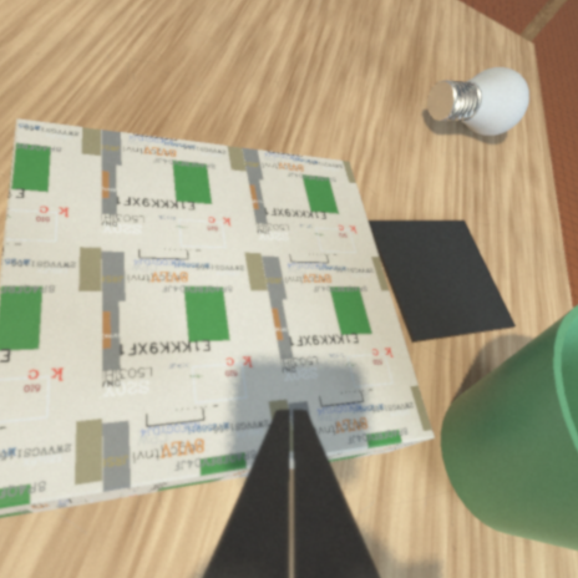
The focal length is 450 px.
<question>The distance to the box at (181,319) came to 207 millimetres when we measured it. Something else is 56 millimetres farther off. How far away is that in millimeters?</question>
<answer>263</answer>
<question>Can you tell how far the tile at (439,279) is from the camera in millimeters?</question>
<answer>339</answer>
